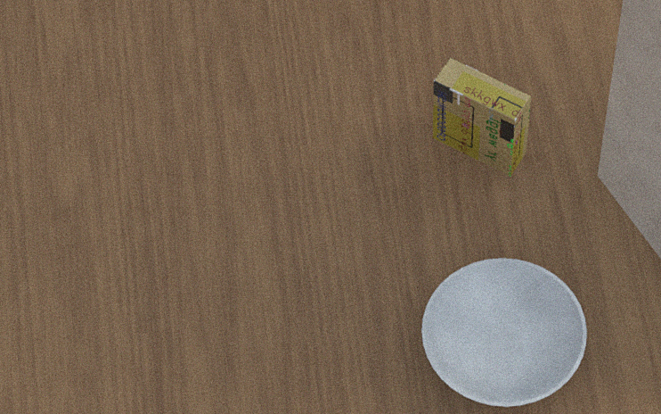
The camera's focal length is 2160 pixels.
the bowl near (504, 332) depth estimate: 1.79 m.
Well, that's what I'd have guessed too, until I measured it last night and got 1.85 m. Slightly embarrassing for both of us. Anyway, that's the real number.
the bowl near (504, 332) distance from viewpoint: 1.85 m.
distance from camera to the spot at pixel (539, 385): 1.82 m.
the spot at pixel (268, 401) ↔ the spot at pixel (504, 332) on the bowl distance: 0.21 m.
